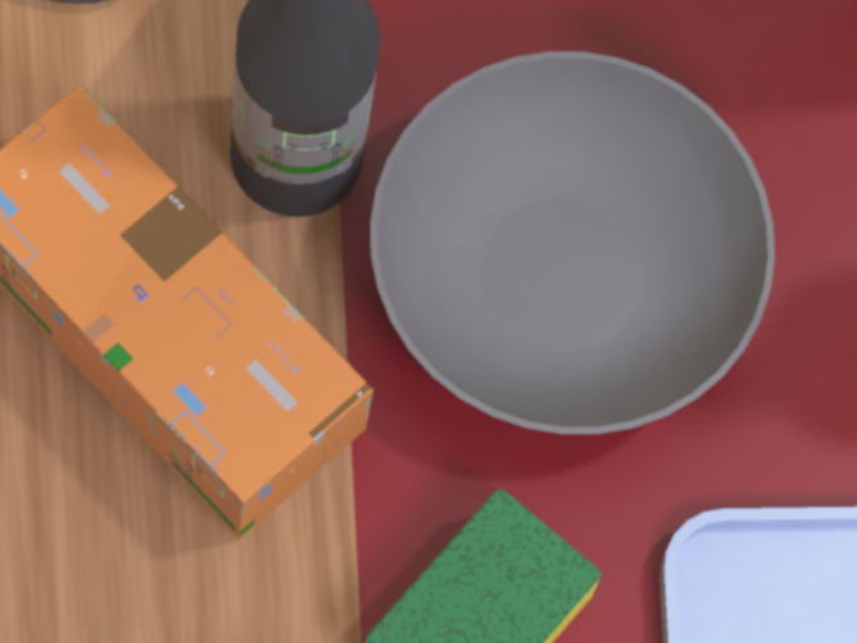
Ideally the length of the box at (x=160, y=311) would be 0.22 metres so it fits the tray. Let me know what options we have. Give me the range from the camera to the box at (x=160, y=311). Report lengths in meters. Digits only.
1.61
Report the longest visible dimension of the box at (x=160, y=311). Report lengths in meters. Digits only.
0.19
